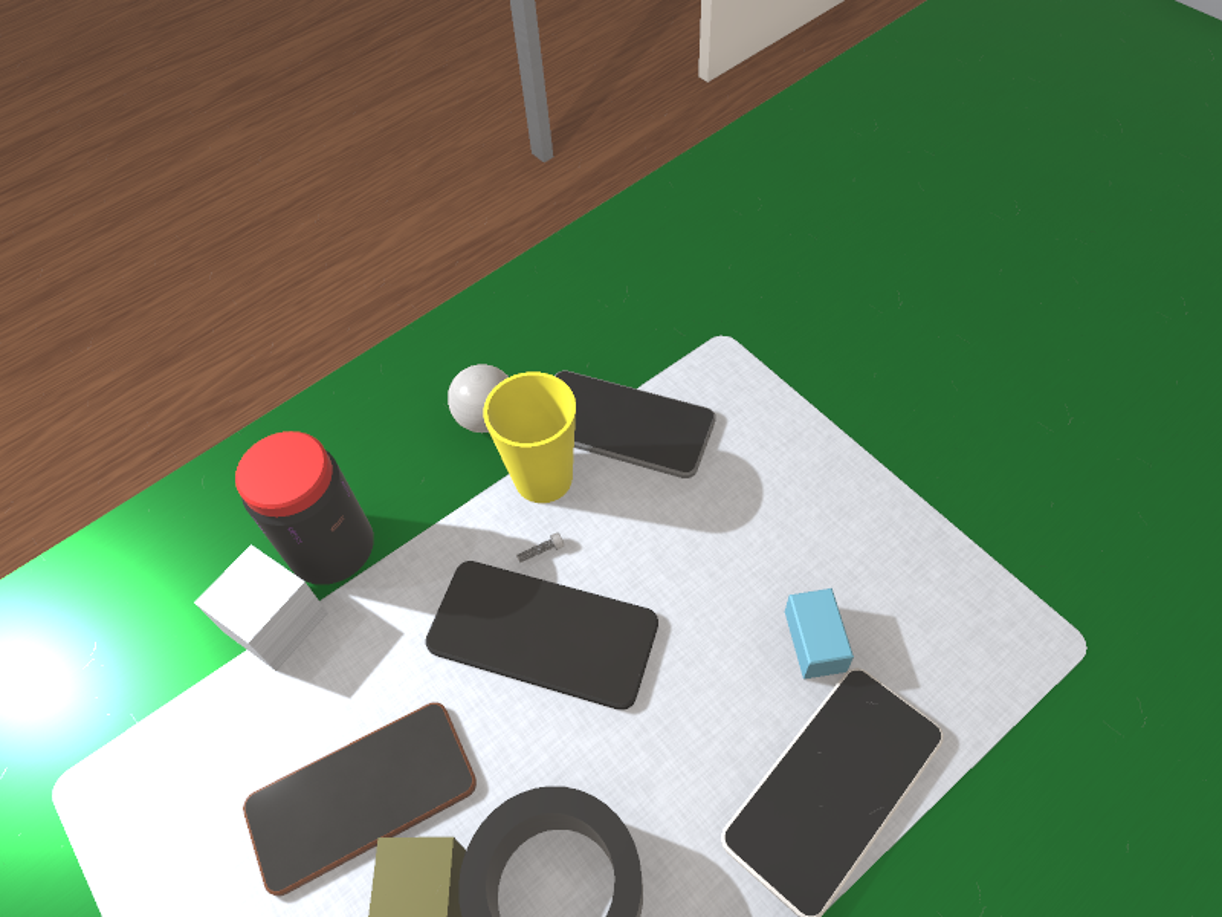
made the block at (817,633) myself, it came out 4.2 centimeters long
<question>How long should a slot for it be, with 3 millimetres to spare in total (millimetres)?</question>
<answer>45</answer>
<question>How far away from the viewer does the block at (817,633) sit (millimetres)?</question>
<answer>458</answer>
